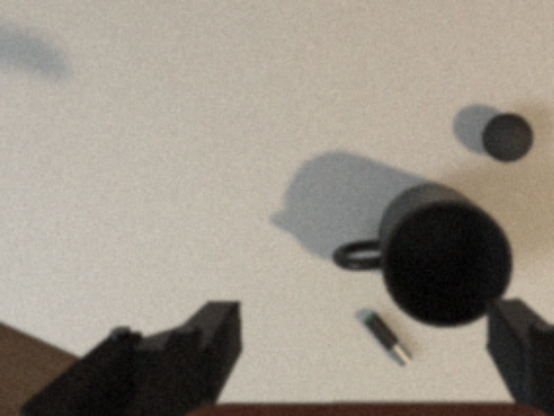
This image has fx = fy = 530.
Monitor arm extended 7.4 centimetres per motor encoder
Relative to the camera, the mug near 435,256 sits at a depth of 43.9 centimetres.
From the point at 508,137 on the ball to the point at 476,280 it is 11.3 centimetres.
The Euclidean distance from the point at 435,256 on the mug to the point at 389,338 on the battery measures 8 centimetres.
